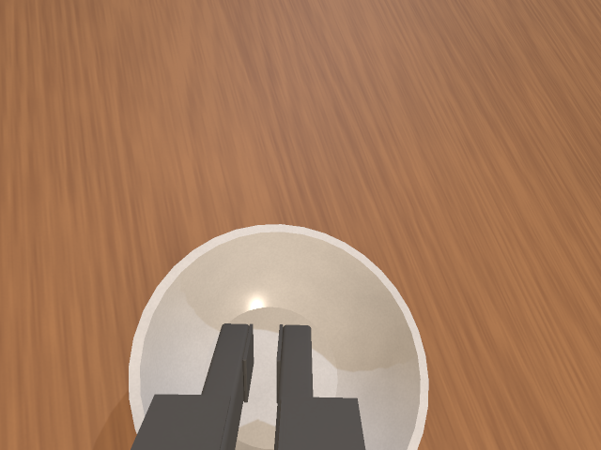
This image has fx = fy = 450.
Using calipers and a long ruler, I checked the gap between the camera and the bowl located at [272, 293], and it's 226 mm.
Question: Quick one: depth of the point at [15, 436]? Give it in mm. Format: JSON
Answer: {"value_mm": 179}

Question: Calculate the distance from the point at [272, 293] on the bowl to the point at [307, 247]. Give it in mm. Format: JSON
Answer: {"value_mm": 31}

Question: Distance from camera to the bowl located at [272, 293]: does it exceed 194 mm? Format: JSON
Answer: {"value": true}

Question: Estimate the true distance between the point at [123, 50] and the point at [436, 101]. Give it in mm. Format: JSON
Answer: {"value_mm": 222}

